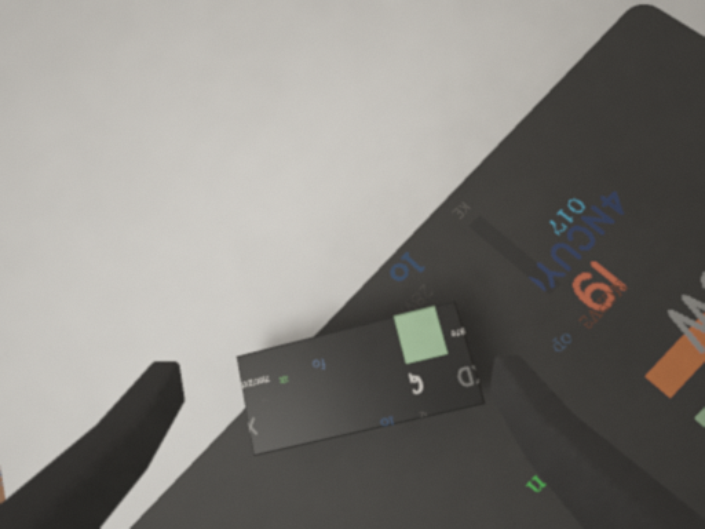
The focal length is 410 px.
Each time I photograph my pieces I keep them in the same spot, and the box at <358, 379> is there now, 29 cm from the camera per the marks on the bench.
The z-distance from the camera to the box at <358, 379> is 29 cm.
